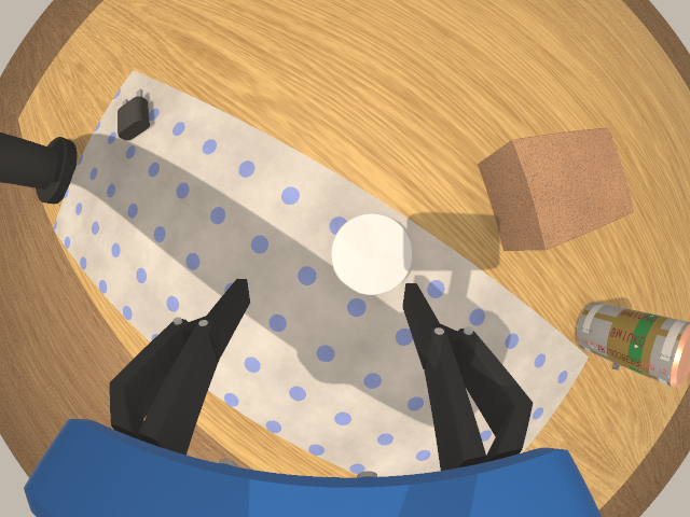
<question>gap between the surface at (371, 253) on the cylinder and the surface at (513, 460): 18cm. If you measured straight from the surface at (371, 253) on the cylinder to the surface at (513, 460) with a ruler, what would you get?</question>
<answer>18cm.</answer>
